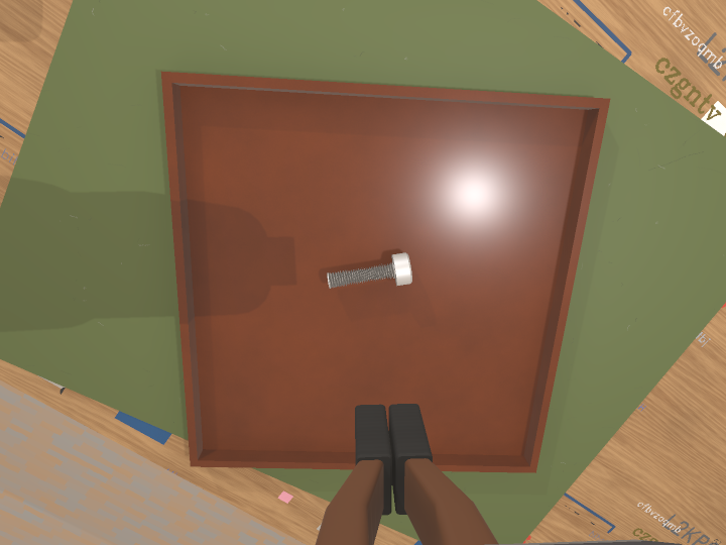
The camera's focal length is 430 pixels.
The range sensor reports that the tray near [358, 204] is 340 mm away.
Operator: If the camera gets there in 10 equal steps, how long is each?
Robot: 34 mm
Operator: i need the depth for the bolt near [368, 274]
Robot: 339 mm
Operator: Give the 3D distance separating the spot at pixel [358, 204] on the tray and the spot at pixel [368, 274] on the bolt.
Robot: 56 mm
